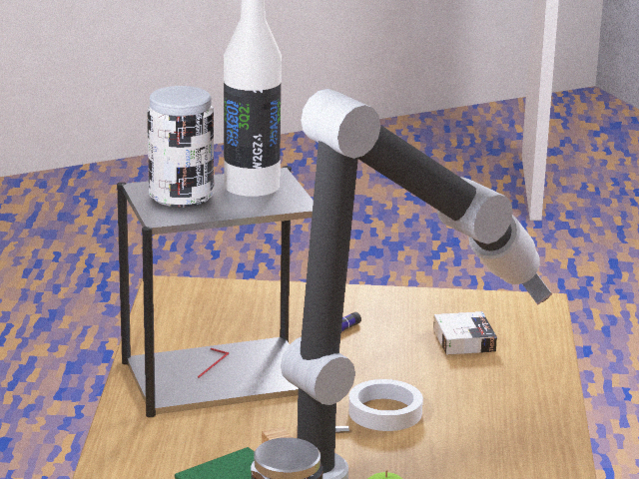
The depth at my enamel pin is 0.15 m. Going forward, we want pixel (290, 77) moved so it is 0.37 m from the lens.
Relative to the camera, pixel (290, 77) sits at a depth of 5.39 m.
